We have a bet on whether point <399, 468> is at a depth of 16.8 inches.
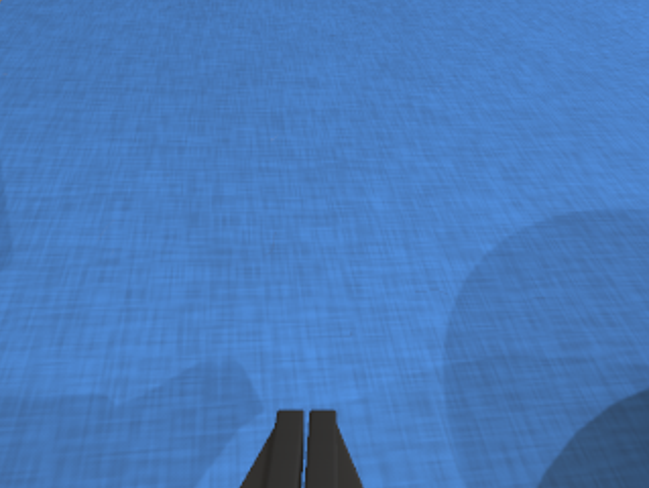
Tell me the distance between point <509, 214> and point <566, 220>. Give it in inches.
0.8 inches
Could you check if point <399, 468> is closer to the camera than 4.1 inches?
no
